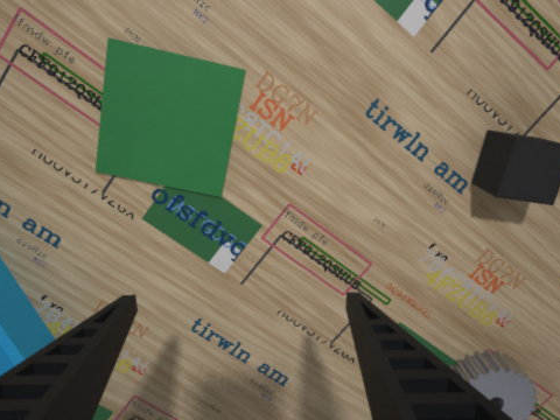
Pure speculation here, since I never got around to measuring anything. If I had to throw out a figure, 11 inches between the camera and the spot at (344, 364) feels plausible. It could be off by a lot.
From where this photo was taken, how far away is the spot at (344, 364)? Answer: 10.9 inches
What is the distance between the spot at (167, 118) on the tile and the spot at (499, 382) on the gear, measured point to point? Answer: 9.9 inches
